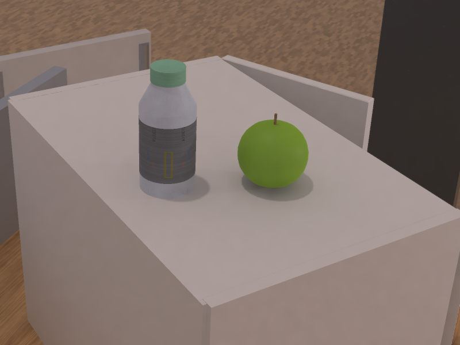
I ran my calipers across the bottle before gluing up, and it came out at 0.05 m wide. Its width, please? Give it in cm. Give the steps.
Real size = 5.0 cm (from the question)
There's nothing to calculate: the width is 5.0 cm.
